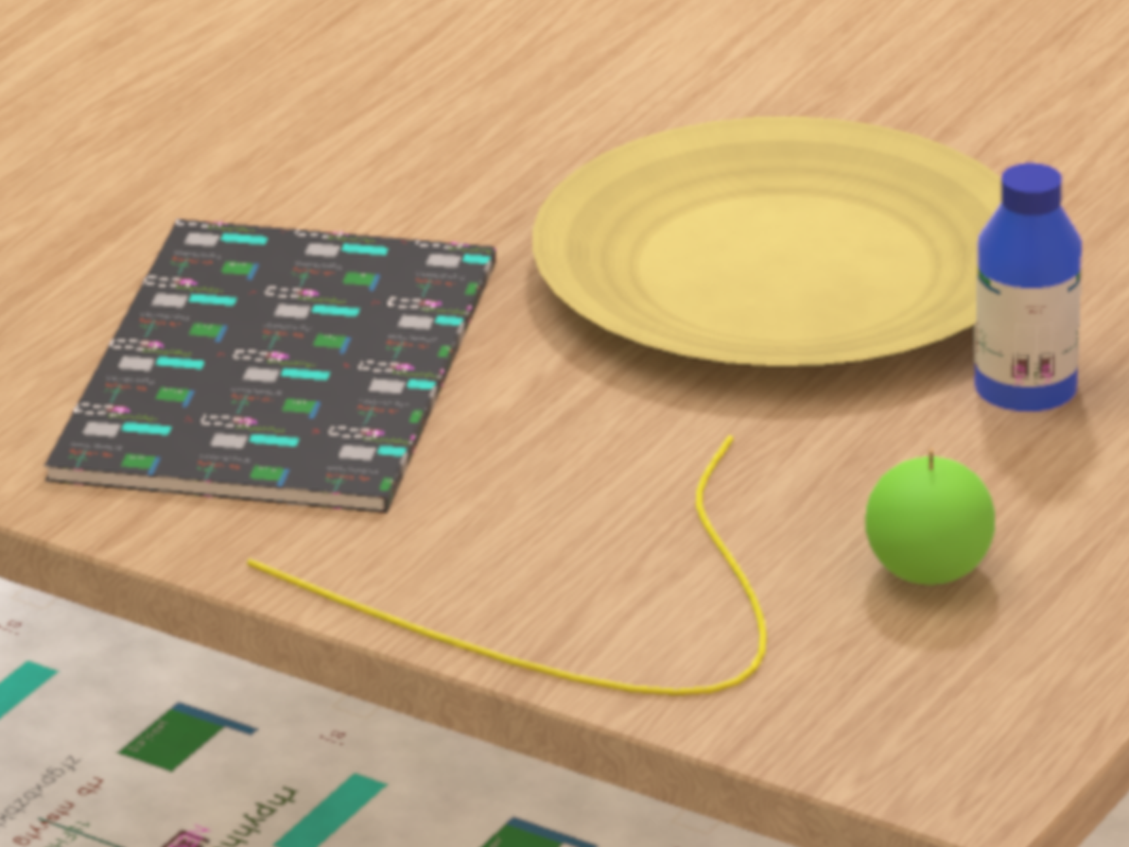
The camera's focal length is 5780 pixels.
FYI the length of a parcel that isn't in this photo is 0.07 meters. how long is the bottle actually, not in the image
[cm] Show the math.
Depth ≈ 283.6 cm
Edges: (1025, 411), (1031, 164)
Size in pixels = sqrt((1031 - 1025)^2 + (411 - 164)^2) = 247 px
Actual size = depth * size in pixels / focal length = 283.6 * 247 / 5780 = 12.1 cm
